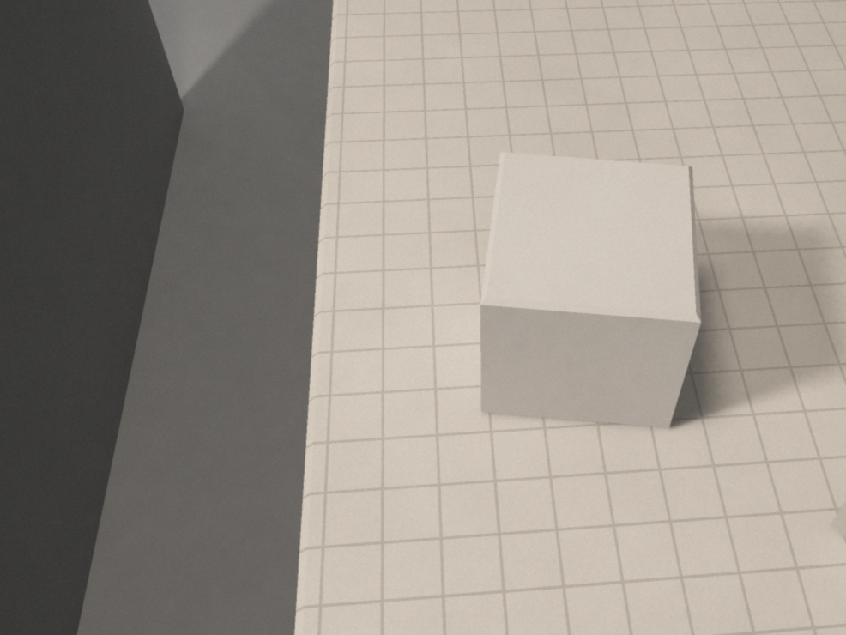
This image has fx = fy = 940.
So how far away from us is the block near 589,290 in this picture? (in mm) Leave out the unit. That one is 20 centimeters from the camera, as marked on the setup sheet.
200
